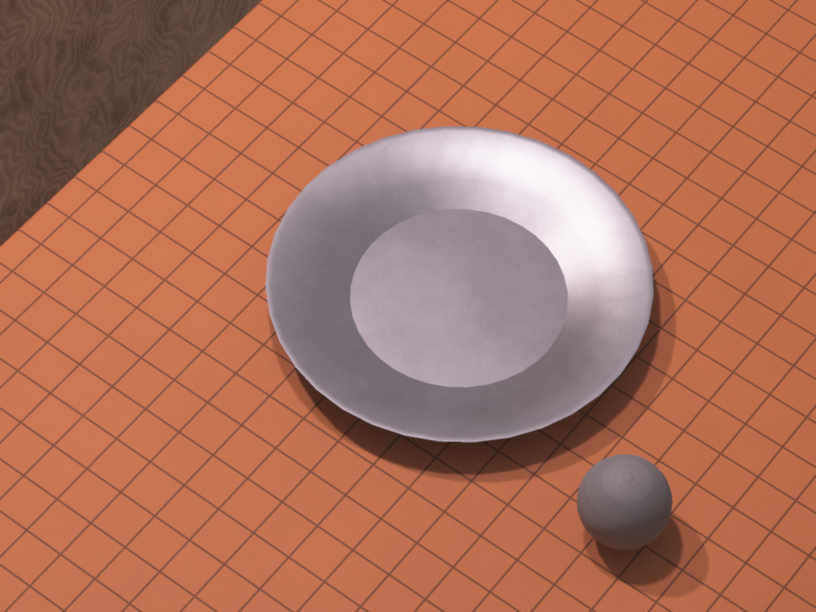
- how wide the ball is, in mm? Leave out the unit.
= 42
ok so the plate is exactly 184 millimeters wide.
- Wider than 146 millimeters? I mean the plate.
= yes
